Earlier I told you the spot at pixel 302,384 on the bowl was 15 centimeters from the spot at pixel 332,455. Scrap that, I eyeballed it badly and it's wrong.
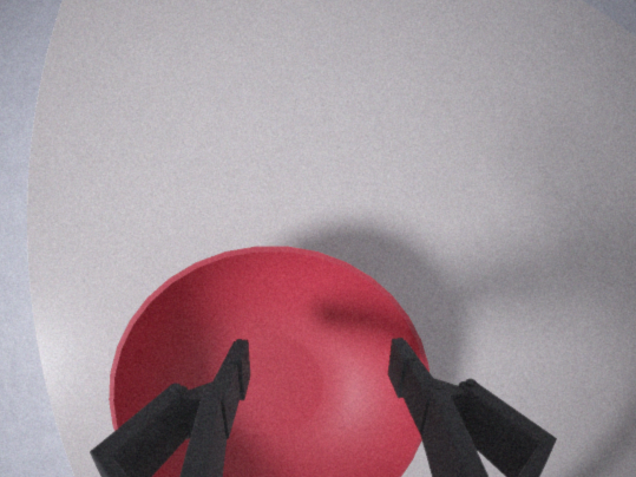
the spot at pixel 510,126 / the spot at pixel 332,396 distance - 29.8 centimeters
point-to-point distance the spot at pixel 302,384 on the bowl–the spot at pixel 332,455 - 5.8 centimeters
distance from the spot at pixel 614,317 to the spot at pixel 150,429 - 48 centimeters
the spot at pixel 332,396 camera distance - 22.3 centimeters
